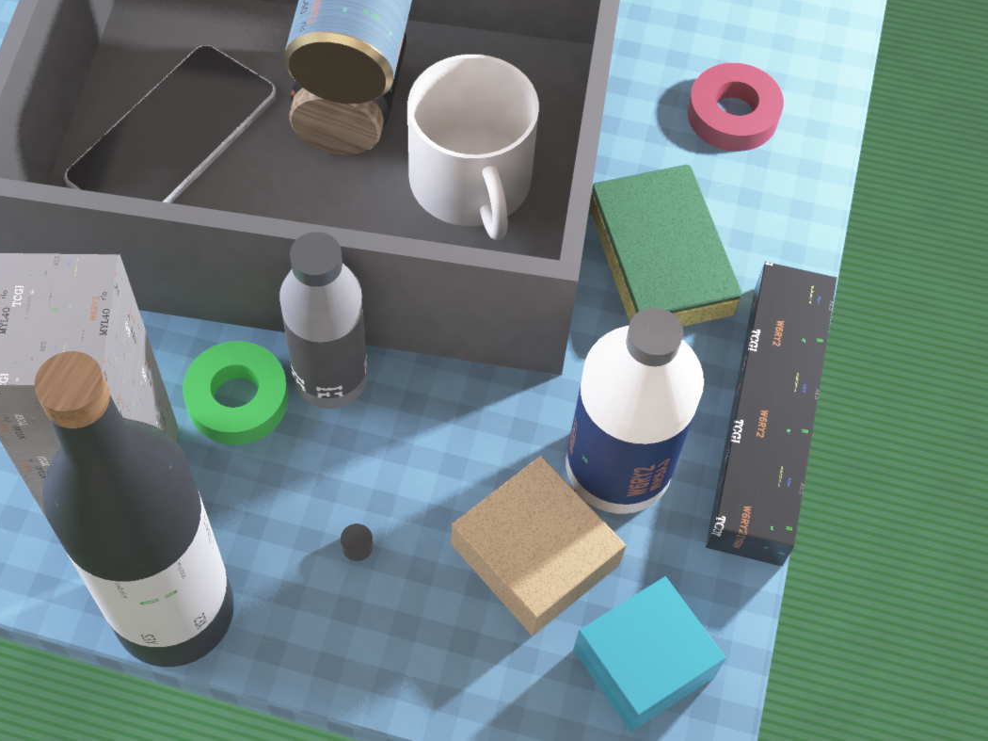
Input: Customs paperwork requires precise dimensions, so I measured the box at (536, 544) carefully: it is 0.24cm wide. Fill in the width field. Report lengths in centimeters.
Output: Roughly 7.9cm. The 0.24cm figure must have the wrong number or unit.
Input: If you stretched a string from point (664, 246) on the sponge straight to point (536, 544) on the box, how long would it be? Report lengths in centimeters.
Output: approx. 24.1cm
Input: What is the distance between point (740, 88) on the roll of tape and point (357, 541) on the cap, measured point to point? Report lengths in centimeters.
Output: approx. 45.5cm
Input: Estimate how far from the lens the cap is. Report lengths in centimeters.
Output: approx. 91.4cm
